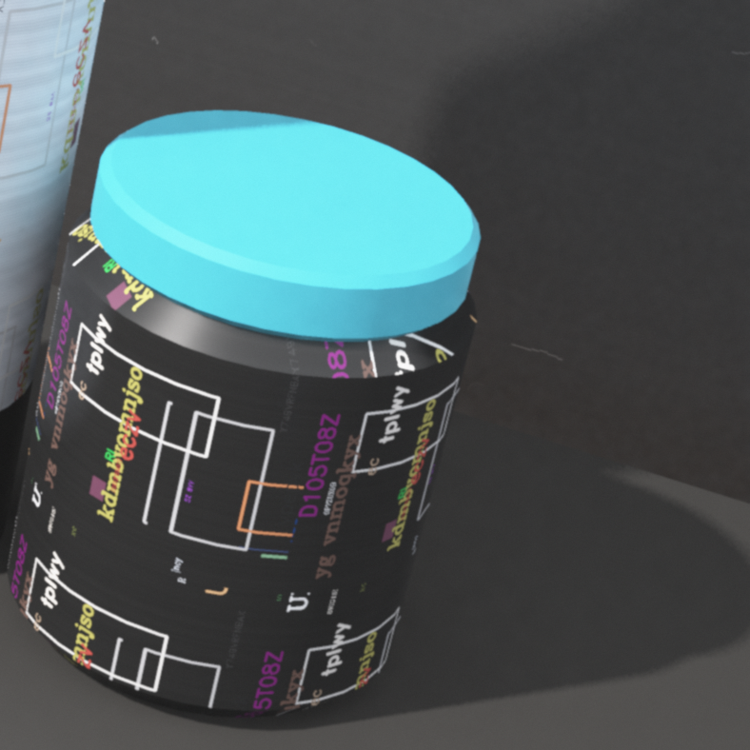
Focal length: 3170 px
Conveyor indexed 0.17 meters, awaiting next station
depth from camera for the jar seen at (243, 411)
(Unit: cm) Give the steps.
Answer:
Physical size ≈ 8.4 cm
Edge pixels: (45, 366), (438, 464)
Apparent size = √((438 - 45)² + (464 - 366)²) = 405 px
Distance from the camera = focal length · physical size / apparent size = 3170 · 8.4 / 405 = 65.7 cm
